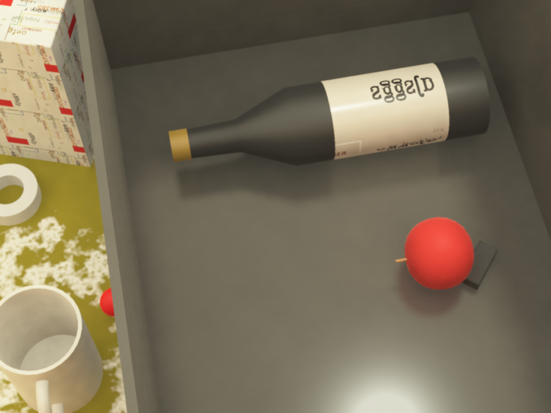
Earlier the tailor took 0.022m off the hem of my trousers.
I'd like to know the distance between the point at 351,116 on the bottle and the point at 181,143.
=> 0.161m
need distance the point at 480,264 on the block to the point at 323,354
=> 0.168m
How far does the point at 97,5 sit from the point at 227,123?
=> 0.167m
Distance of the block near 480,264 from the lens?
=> 0.944m
